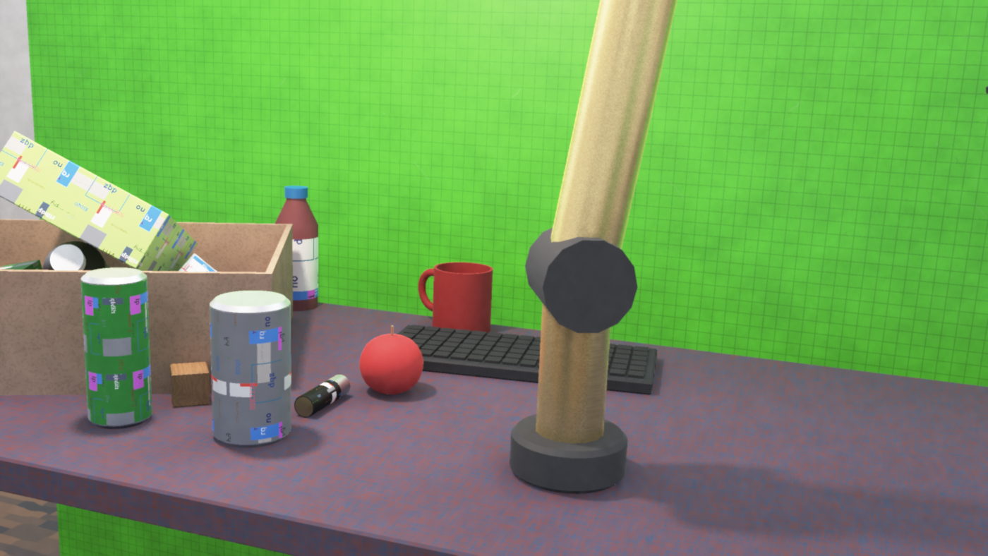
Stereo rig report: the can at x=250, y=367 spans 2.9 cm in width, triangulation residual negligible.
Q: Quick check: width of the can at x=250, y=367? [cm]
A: 2.9cm
